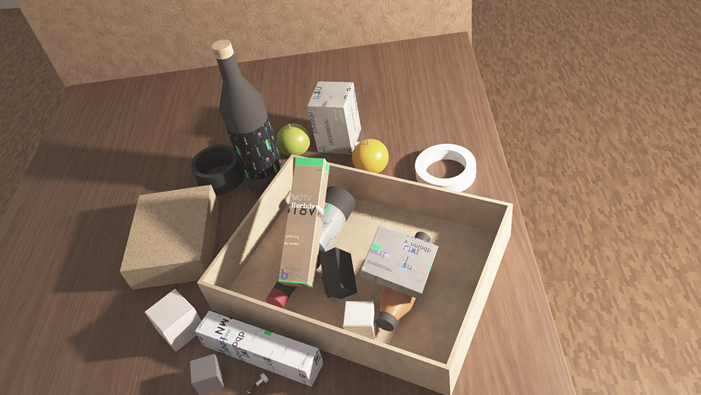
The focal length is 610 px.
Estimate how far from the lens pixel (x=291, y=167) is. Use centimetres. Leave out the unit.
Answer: 109.4
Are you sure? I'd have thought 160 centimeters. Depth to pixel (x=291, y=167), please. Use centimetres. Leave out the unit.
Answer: 109.4
